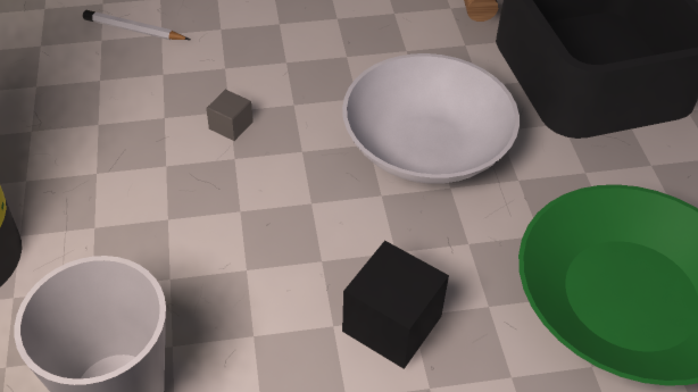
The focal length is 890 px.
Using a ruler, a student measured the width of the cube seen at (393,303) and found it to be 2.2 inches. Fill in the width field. 2.2 inches
